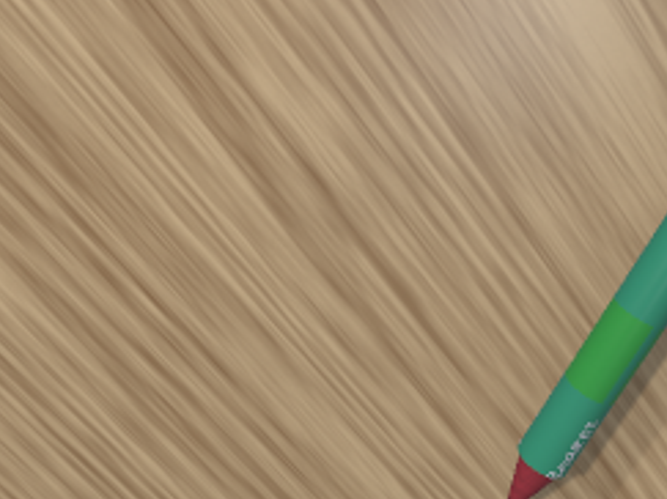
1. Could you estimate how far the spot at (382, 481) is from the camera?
16.5 cm.
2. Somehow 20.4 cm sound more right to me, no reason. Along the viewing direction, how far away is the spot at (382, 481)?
16.5 cm.
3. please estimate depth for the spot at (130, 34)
14.5 cm.
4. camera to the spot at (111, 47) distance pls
14.6 cm.
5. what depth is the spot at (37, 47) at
14.8 cm.
